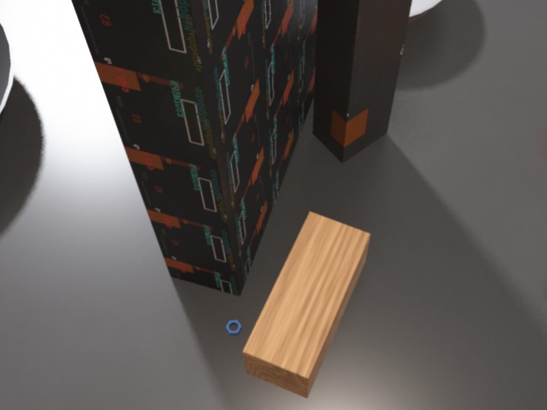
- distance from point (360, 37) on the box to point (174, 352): 0.249 m.
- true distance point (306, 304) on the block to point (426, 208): 0.146 m.
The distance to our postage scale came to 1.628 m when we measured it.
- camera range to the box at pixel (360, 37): 0.471 m.
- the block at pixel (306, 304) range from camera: 0.48 m.
